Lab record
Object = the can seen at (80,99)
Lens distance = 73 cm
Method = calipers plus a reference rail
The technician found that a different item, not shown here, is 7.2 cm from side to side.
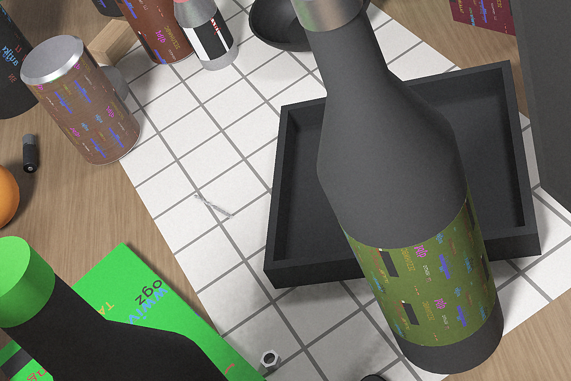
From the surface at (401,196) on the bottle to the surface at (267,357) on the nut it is 23.6 cm.
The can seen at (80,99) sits 73 cm from the camera.
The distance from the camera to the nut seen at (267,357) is 58.3 cm.
